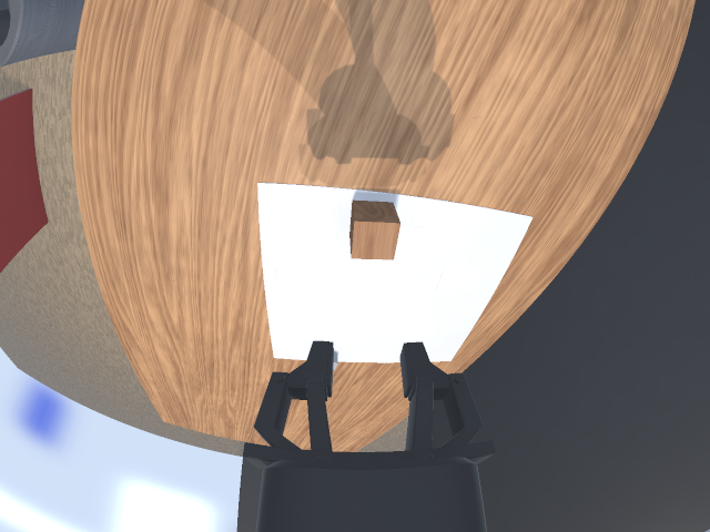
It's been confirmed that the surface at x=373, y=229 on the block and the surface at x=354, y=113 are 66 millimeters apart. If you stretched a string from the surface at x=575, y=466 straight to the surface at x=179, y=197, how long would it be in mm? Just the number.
548
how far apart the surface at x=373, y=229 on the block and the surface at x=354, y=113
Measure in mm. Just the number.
66
